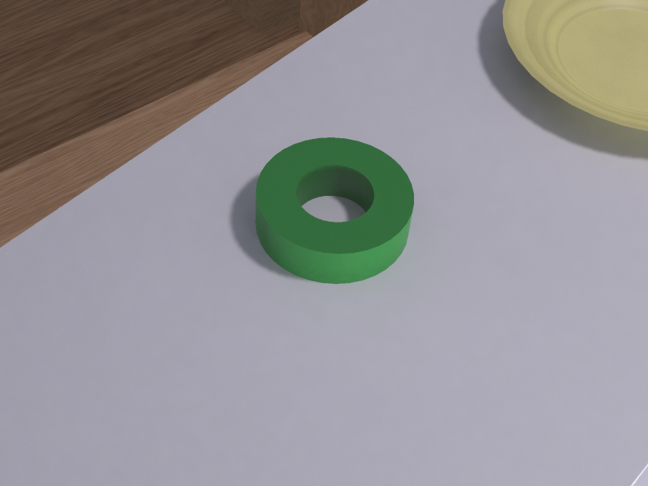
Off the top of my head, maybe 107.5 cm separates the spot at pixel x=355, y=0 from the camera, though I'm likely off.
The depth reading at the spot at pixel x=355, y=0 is 111.6 cm.
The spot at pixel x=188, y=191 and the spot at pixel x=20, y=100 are 205.7 cm apart.
